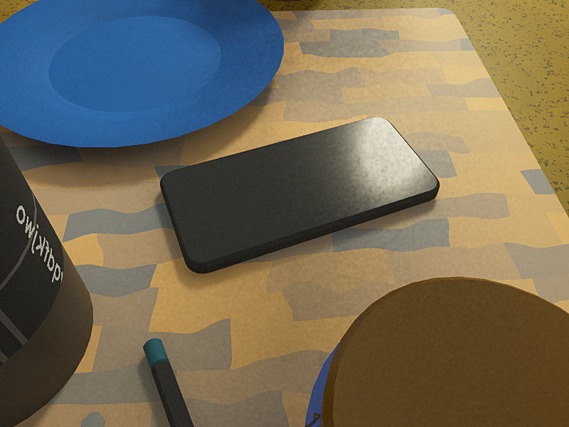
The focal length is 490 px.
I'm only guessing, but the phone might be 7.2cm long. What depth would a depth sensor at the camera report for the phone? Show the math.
Actual size ~ 14.0 cm
Edges: (173, 227), (412, 149)
Size in the image = sqrt((412 - 173)**2 + (227 - 149)**2) = 251 px
Depth = focal length * actual size / size in the image = 490 * 14.0 / 251 = 27.3 cm
